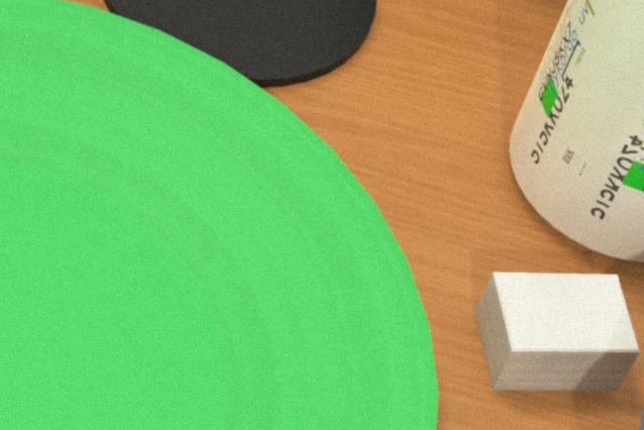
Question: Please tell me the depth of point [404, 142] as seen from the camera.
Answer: 55.2 centimeters

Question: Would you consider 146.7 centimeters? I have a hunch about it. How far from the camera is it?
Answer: 55.2 centimeters

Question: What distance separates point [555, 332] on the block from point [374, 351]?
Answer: 5.3 centimeters

